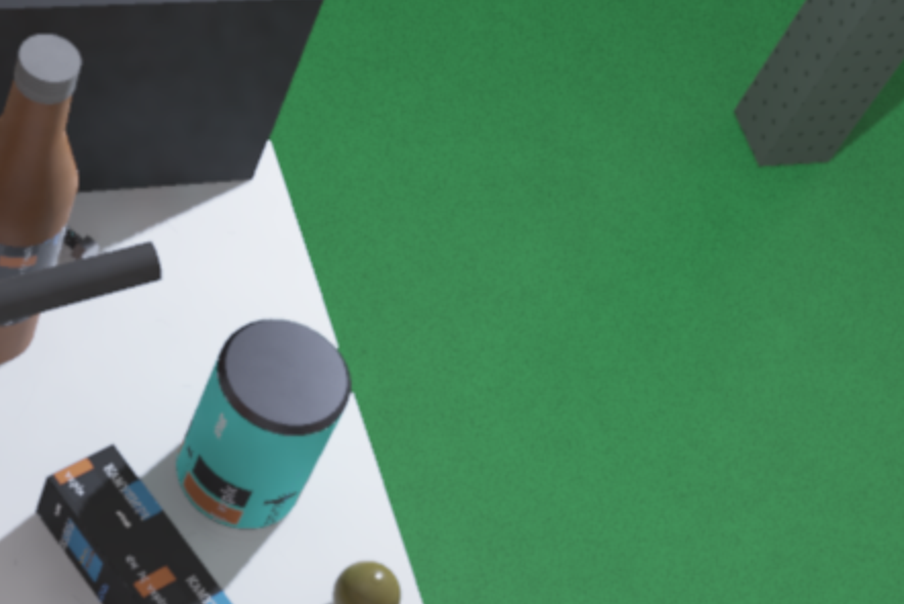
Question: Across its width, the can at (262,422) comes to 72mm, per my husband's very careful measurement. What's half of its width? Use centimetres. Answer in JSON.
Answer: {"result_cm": 3.6}

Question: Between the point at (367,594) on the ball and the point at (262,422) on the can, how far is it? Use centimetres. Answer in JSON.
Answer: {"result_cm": 11.8}

